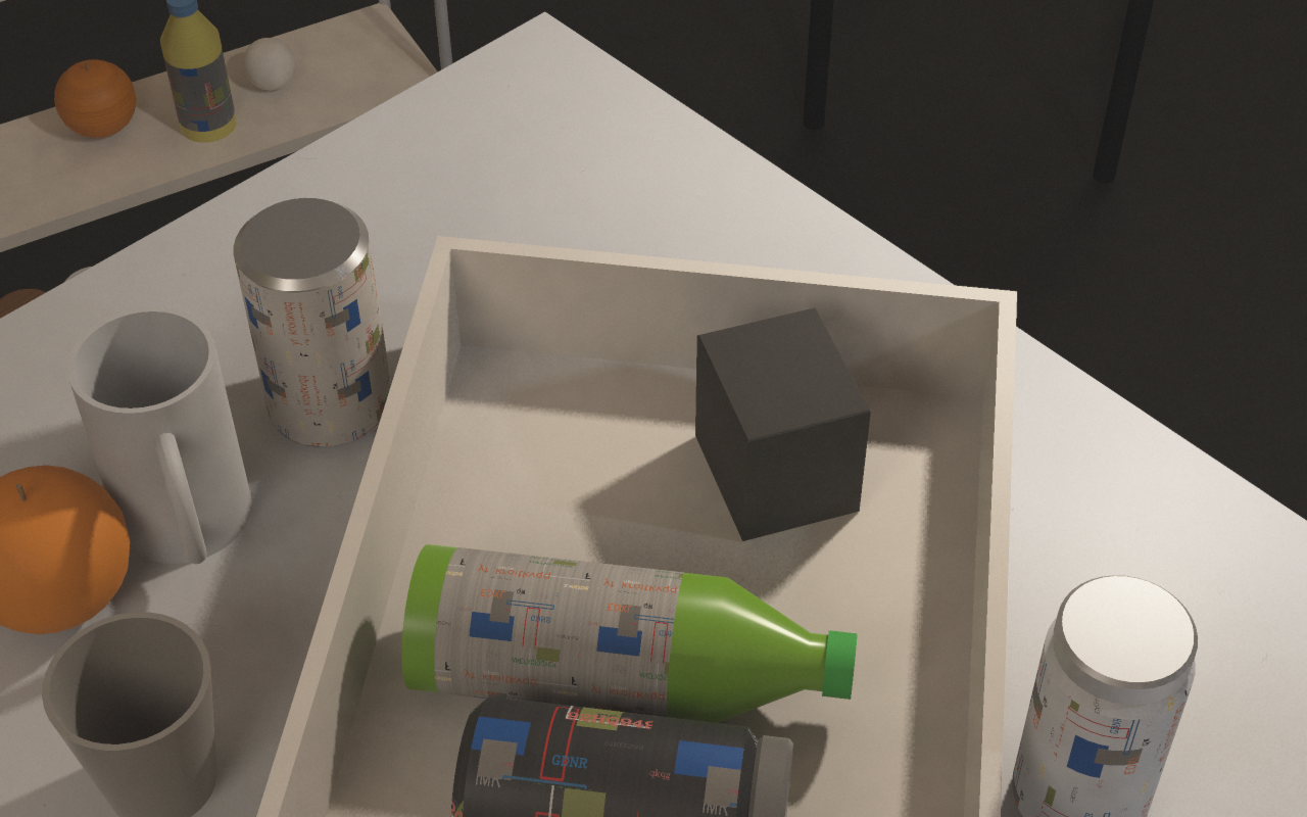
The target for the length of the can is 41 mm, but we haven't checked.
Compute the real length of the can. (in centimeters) 13.3 cm
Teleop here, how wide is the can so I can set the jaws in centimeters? 6.4 cm
